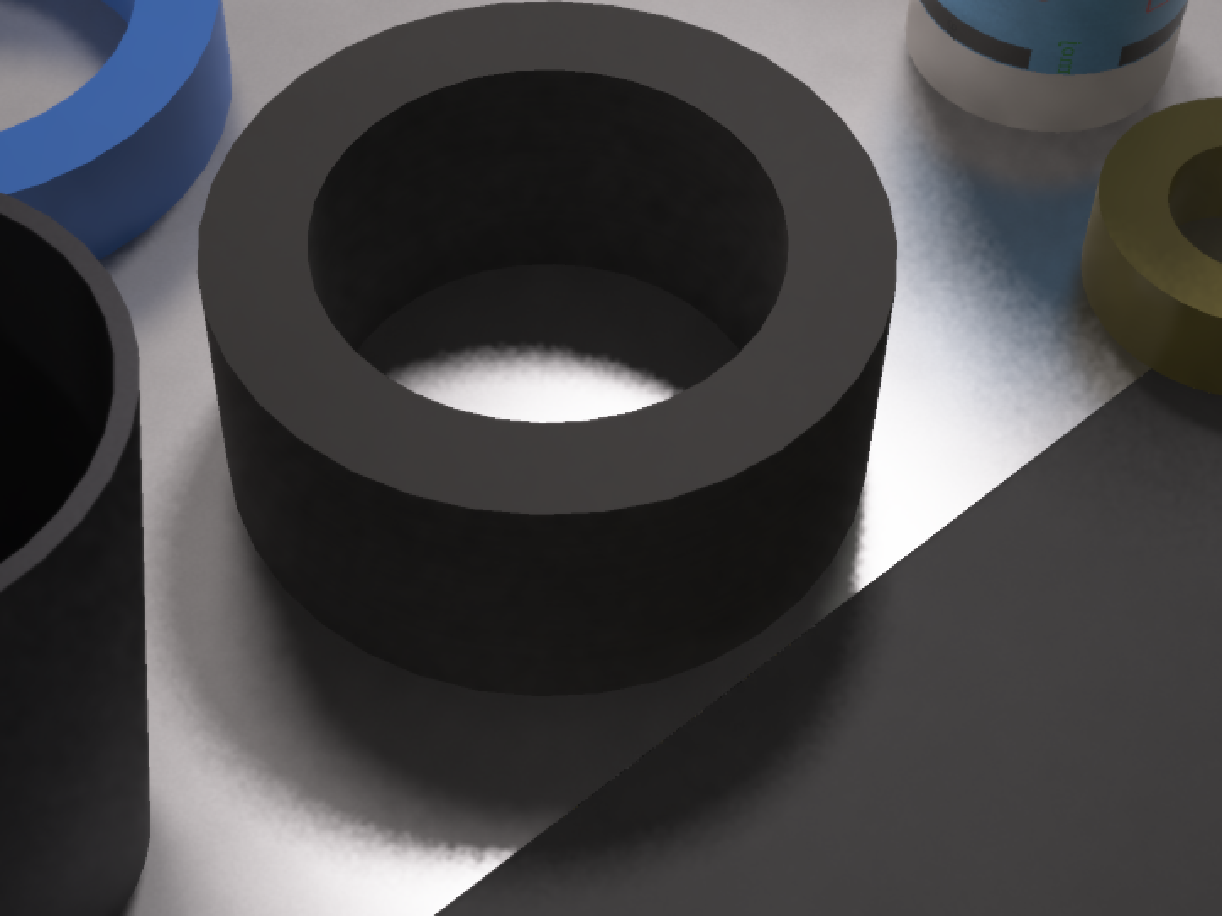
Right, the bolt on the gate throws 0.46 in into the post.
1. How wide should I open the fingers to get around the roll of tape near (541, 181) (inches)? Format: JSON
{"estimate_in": 4.1}
